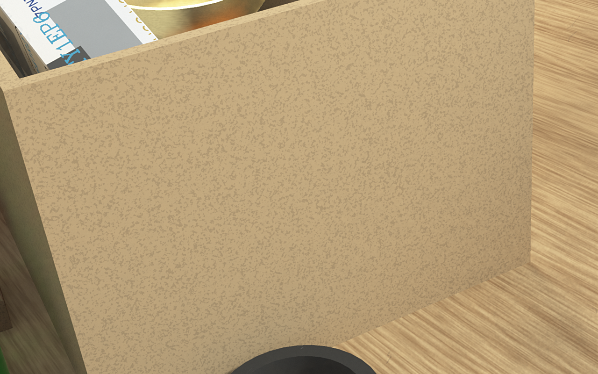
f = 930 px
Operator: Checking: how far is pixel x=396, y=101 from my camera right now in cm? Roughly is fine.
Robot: approx. 52 centimeters
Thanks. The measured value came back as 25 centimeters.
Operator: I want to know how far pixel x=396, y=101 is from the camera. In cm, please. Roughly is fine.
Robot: 25 centimeters
